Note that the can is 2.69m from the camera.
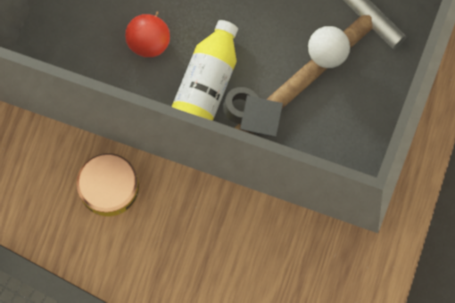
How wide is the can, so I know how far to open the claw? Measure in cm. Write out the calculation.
Depth = 269.0 cm (your figure)
Endpoints: (77, 184), (138, 184)
Size in the image = 138 - 77 = 61 px
Focal length ≈ 1930 px
Physical size = depth × size in the image / focal length = 269.0 × 61 / 1930 = 8.5 cm
